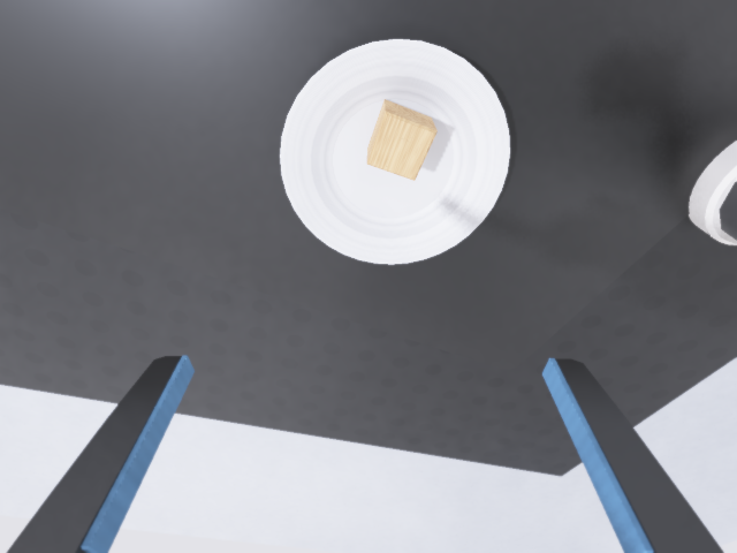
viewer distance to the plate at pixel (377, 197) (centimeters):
27
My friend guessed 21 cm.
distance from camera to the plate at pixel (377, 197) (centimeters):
27
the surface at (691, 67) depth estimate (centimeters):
22
